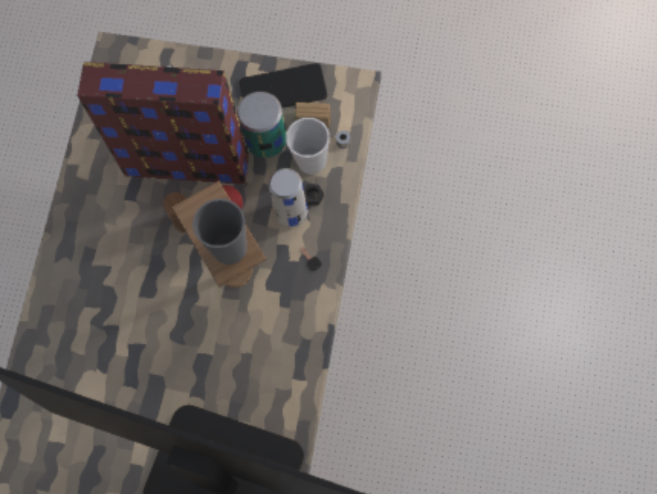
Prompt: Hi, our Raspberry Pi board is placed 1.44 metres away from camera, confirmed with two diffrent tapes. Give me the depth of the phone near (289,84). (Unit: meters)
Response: About 1.9 metres.

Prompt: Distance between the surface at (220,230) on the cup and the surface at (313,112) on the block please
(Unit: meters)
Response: About 0.35 metres.

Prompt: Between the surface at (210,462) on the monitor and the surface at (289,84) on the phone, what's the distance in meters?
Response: About 0.75 metres.

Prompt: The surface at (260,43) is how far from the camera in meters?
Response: About 2.64 metres.

